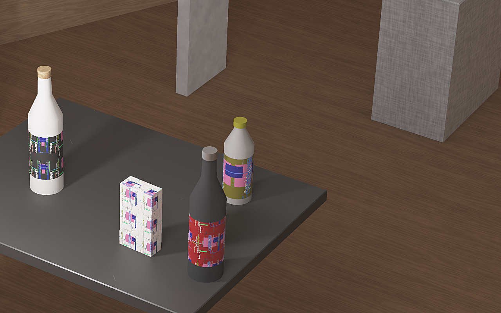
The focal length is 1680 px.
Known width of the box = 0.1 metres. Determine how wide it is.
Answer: 0.1 metres.
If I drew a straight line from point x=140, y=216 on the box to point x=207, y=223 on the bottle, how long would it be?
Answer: Around 0.19 metres.
